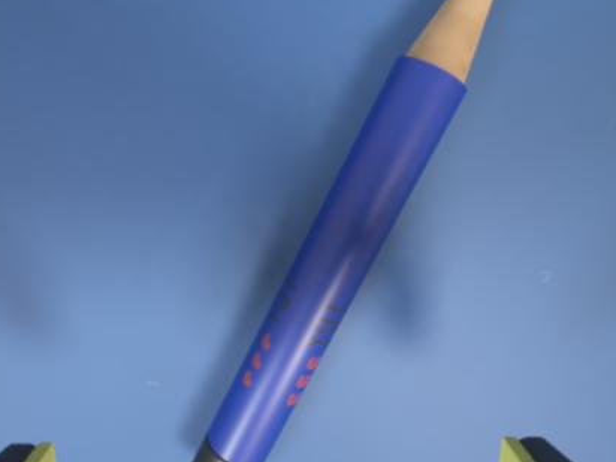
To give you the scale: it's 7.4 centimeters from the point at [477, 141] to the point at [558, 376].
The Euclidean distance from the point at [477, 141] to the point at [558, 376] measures 7.4 centimeters.
